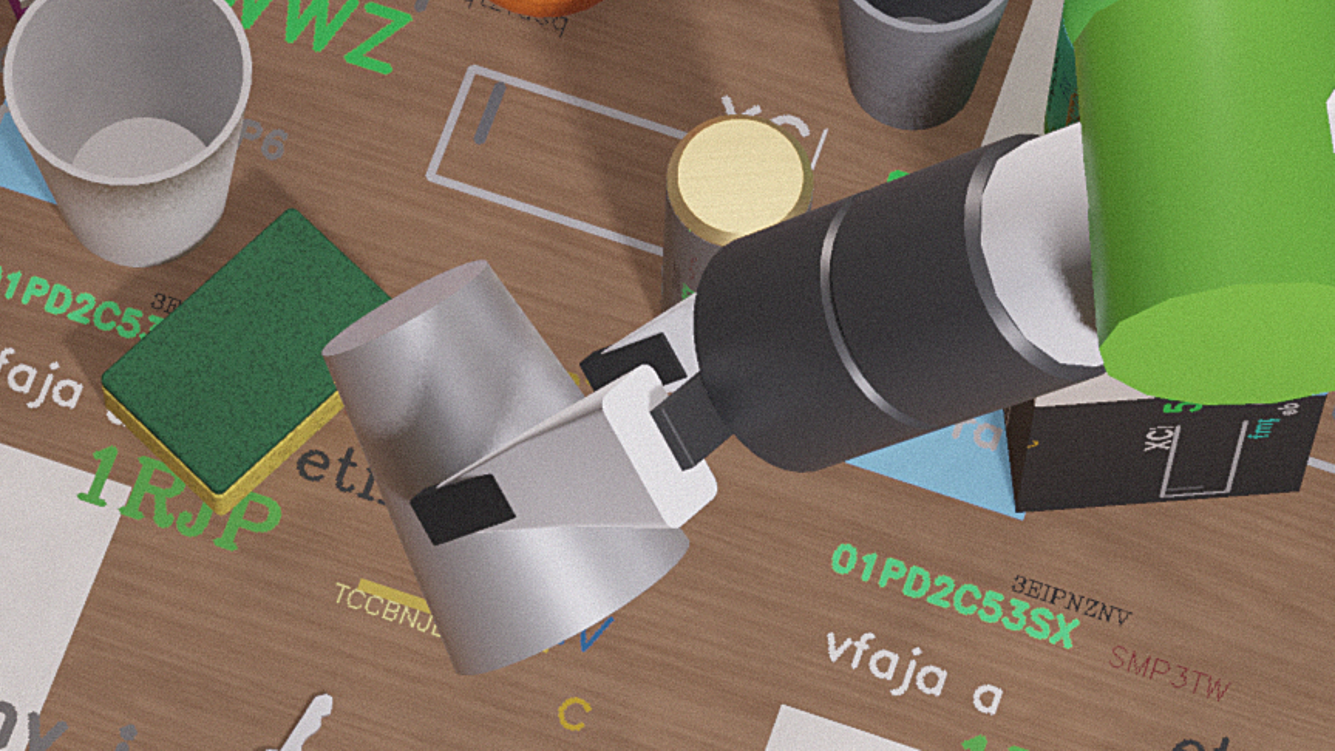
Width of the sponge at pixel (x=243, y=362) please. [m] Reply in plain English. Maybe 0.07 m.
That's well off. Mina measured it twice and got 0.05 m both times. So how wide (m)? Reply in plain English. I'll go with the given 0.05 m.
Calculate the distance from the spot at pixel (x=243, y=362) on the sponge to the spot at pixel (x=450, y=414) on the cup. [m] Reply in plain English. Straight line: 0.29 m.
